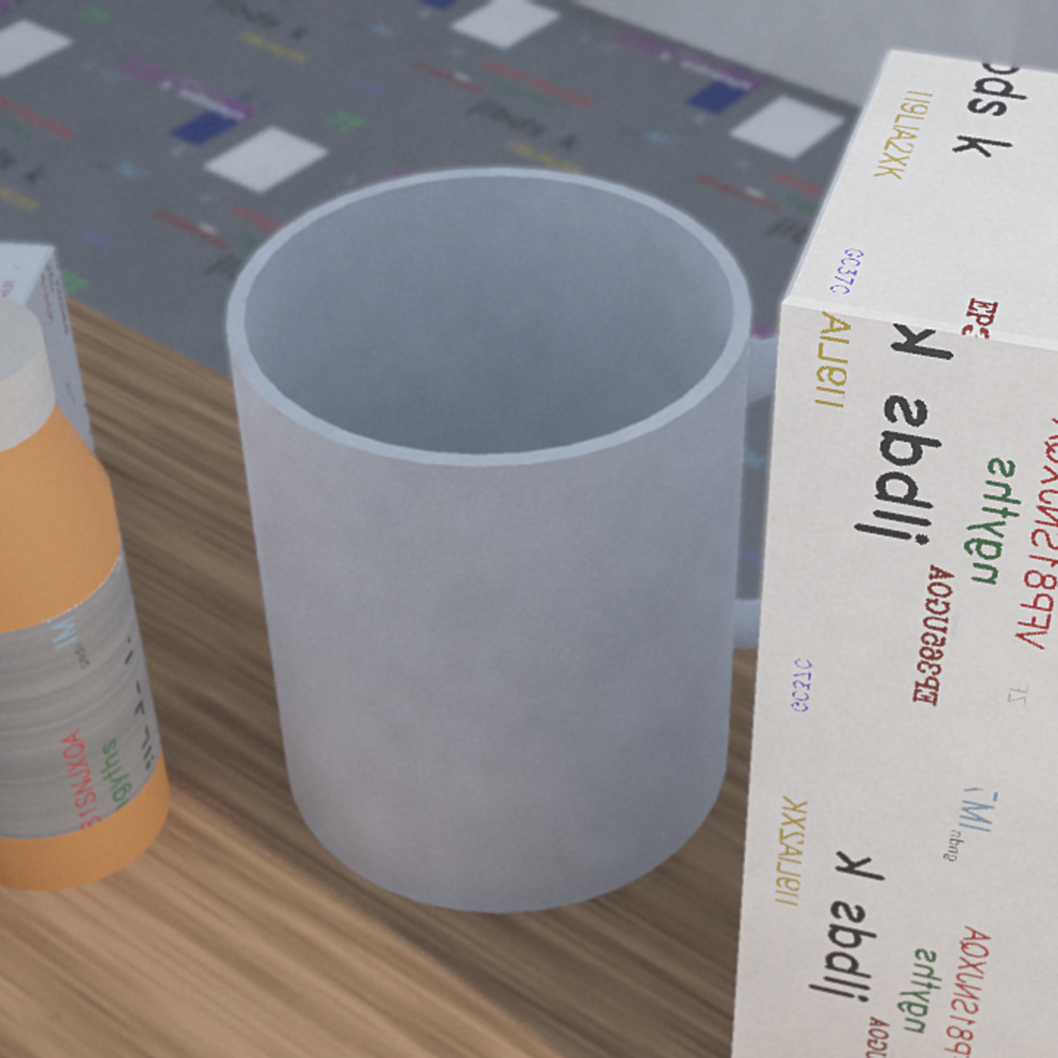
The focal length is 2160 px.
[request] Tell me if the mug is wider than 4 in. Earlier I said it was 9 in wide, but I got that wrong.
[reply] no
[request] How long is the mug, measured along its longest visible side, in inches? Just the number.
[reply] 6
